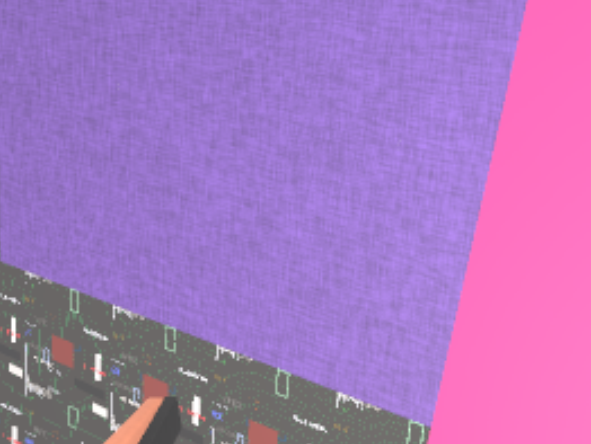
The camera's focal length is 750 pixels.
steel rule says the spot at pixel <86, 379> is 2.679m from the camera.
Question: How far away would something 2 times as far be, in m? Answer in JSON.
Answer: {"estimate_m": 5.358}

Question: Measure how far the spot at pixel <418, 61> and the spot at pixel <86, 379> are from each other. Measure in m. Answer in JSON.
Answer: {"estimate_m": 2.396}

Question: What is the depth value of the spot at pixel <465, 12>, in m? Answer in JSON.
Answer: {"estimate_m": 0.463}

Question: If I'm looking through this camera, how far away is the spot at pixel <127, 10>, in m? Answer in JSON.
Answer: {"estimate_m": 0.642}

